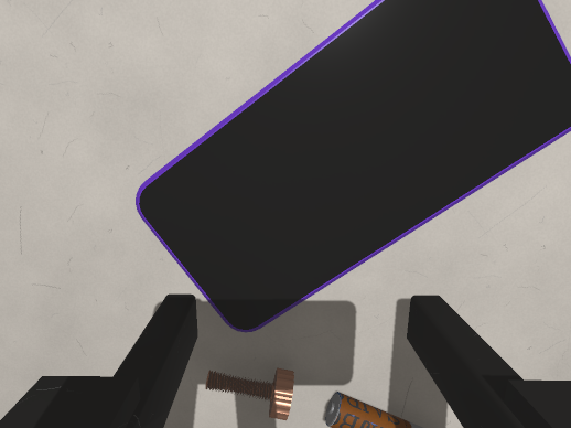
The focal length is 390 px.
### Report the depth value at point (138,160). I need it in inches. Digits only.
5.8

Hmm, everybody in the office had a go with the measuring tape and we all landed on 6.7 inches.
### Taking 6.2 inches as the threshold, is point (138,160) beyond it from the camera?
Yes.

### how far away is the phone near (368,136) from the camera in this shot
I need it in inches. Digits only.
6.2

